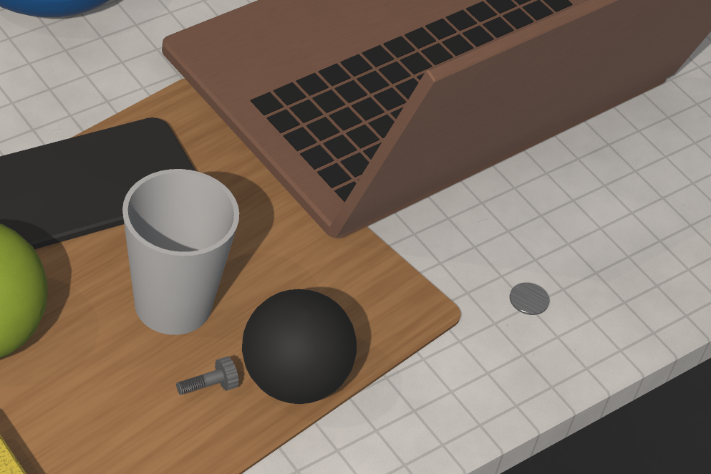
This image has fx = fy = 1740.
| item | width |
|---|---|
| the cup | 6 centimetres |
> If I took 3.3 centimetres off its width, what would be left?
2.7 centimetres.
